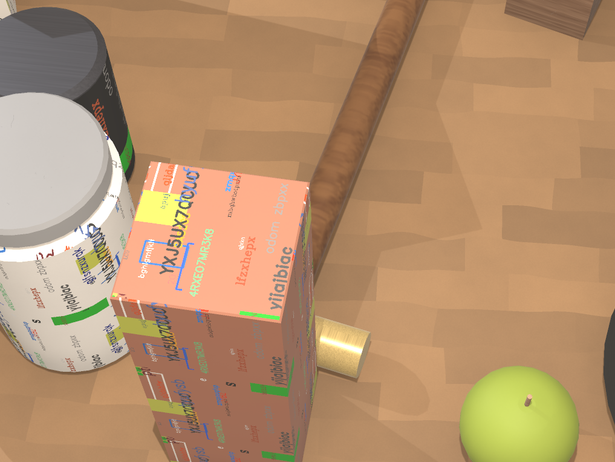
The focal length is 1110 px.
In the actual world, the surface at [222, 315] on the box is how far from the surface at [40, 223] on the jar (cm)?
12.5 cm
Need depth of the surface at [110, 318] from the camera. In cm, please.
59.6 cm
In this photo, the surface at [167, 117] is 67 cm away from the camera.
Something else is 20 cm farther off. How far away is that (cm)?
87 cm
